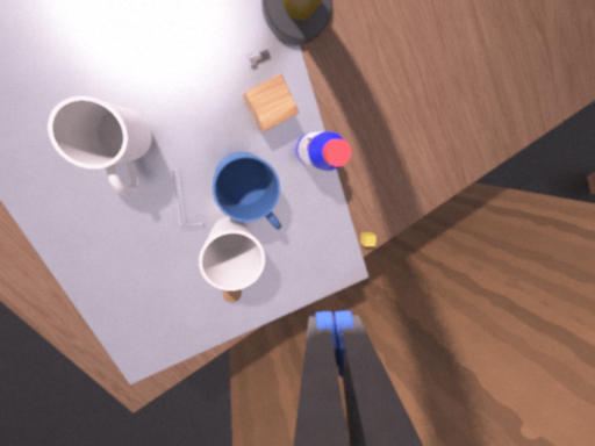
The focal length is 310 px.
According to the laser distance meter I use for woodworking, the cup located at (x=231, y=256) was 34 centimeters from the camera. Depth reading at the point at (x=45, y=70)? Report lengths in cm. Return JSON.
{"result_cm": 27.6}
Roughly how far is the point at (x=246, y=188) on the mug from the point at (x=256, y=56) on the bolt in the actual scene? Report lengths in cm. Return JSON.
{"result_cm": 13.4}
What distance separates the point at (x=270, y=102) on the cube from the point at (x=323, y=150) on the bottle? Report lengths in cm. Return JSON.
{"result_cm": 7.1}
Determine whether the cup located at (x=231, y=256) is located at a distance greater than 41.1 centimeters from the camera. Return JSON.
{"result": false}
